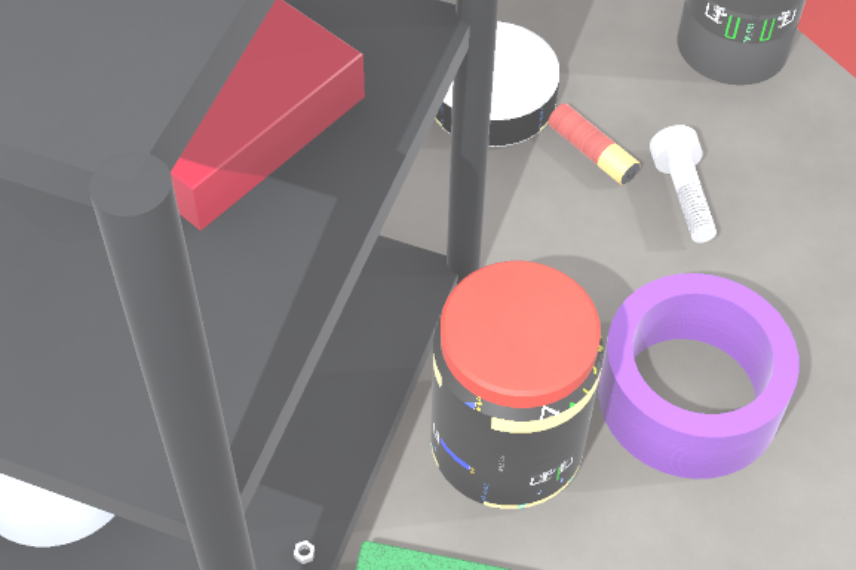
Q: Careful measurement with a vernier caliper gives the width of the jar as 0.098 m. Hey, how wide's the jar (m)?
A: 0.098 m
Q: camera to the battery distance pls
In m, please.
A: about 1.085 m
